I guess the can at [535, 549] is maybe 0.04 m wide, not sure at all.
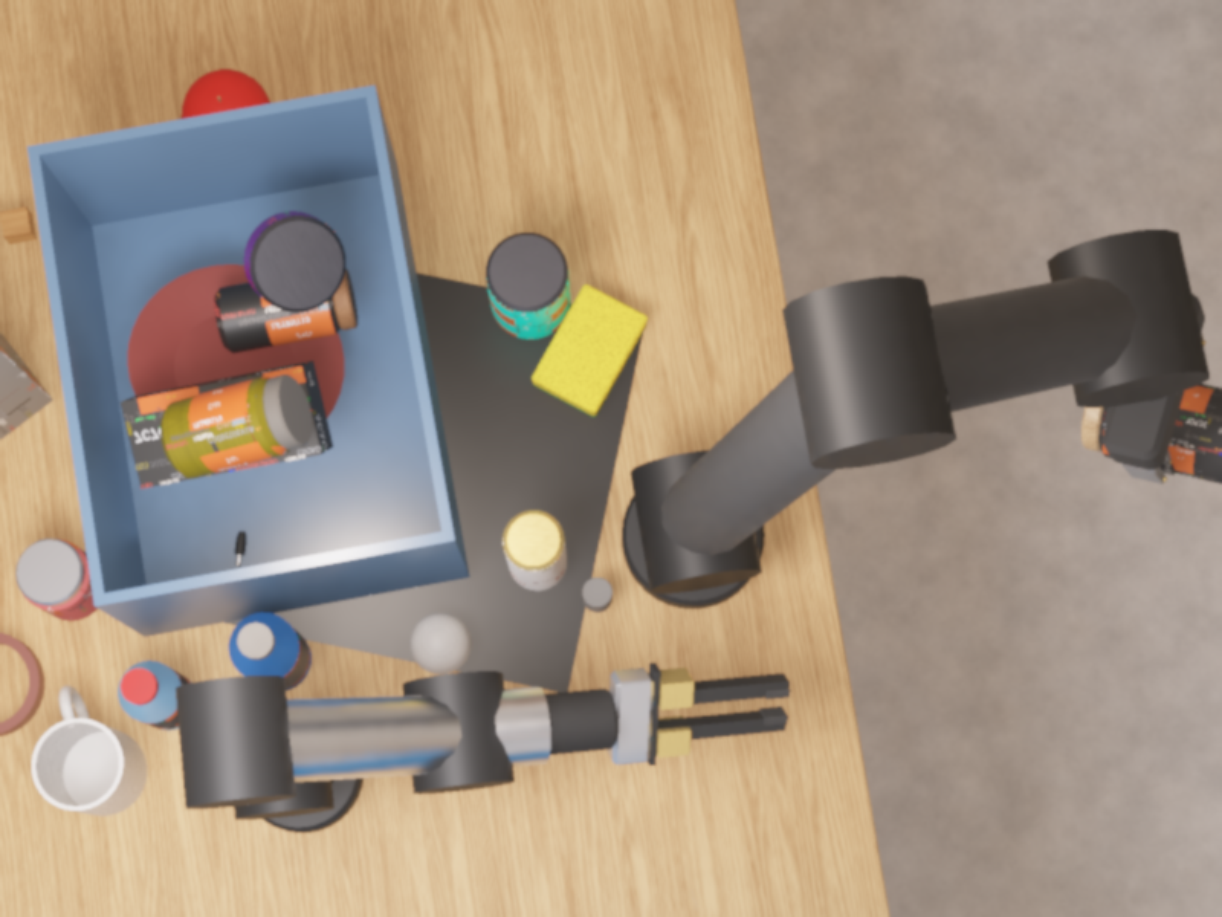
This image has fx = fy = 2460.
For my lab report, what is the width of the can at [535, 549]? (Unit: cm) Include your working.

Distance ≈ 211.2 cm
Endpoints: (504, 550), (565, 550)
Apparent span = 565 - 504 = 61 px
True span = distance · apparent span / focal length = 211.2 · 61 / 2460 = 5.2 cm
